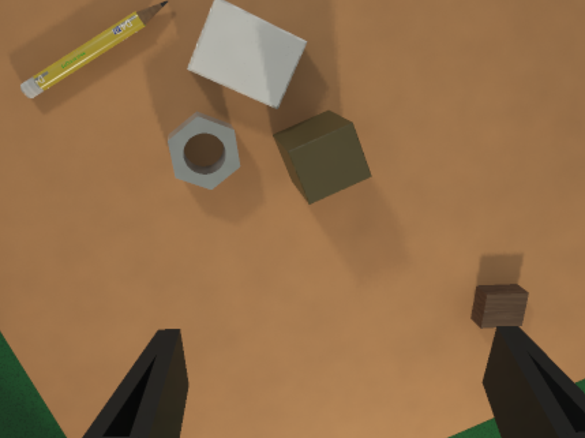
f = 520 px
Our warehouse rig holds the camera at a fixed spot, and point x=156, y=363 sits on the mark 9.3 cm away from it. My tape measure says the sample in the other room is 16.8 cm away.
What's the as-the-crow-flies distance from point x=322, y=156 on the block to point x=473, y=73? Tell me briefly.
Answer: Straight-line distance, point x=322, y=156 on the block to point x=473, y=73: 11.8 cm.
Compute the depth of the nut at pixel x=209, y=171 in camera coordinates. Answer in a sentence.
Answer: The nut at pixel x=209, y=171 is at a depth of 28 cm.
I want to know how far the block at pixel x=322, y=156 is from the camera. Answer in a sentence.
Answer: The camera sees the block at pixel x=322, y=156 at a depth of 25.5 cm.
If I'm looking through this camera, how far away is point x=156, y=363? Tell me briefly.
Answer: The depth of point x=156, y=363 is 9.3 cm.
